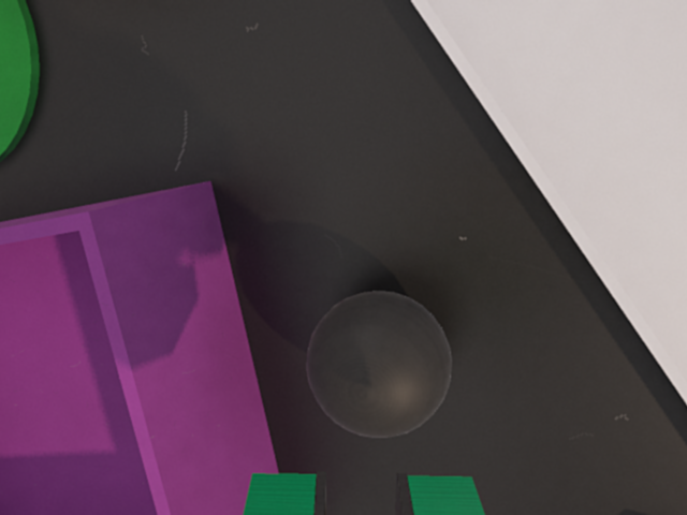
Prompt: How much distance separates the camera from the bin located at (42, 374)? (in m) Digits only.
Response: 0.238

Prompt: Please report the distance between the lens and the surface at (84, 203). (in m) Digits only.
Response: 0.219

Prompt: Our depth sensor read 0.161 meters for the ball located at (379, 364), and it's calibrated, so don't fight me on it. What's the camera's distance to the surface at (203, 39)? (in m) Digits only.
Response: 0.194

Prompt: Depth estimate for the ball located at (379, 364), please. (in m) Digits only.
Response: 0.161

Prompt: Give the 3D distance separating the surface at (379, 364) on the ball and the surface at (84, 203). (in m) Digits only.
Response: 0.127

